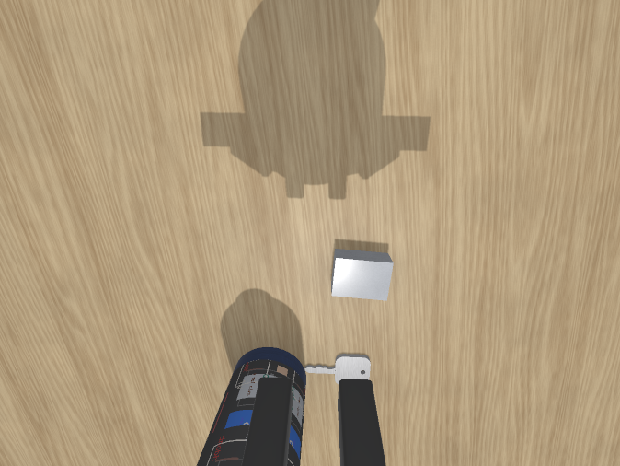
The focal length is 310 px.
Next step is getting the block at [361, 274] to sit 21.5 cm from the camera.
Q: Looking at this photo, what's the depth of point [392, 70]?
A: 18.8 cm.
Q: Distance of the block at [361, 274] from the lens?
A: 20.7 cm.
